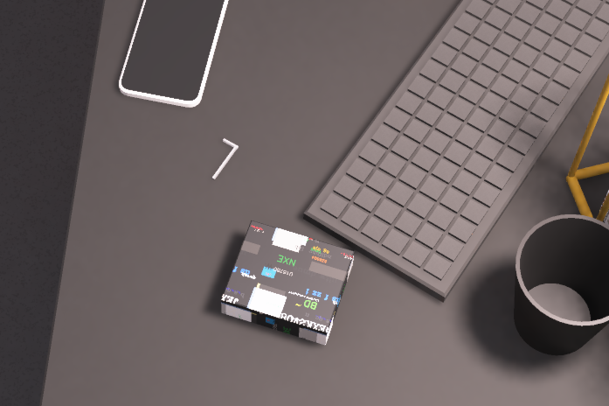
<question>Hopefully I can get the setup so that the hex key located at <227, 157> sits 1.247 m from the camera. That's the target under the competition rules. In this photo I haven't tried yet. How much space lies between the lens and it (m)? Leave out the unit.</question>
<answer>1.172</answer>
